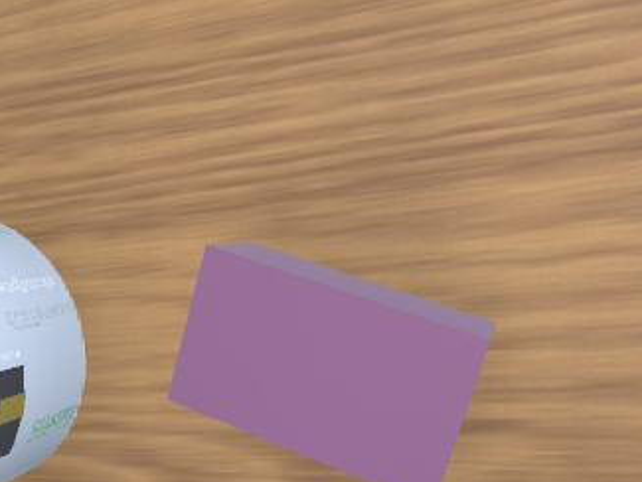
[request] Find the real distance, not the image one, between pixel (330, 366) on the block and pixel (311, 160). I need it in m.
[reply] 0.051
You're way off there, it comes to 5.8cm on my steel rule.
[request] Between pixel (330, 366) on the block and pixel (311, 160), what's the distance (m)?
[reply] 0.058
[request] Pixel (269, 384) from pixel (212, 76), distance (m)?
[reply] 0.087
